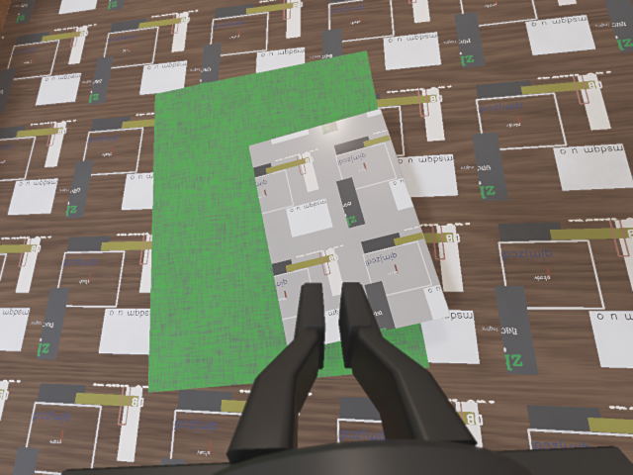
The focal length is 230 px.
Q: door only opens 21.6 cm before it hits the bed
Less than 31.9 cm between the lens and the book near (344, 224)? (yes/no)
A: yes
